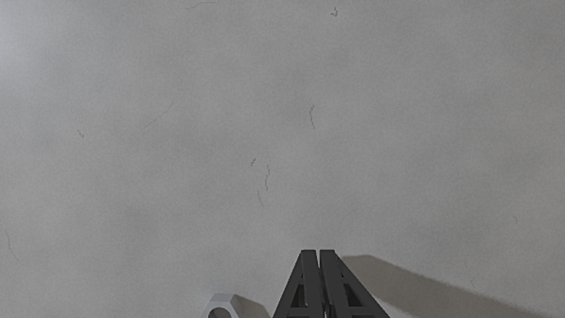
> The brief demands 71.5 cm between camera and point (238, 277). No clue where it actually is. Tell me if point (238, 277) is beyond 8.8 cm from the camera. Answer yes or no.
Yes
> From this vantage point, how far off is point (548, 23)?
Approx. 12.1 cm
